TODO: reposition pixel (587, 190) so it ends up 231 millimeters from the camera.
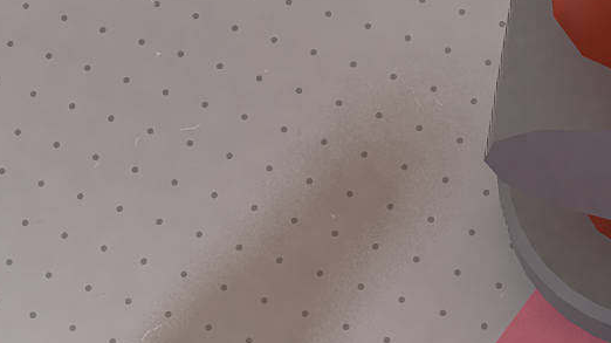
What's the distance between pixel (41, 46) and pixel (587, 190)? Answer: Around 280 millimeters, point to point.
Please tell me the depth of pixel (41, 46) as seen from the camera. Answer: Depth: 1108 millimeters.
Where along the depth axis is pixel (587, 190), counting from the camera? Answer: 900 millimeters, roughly.
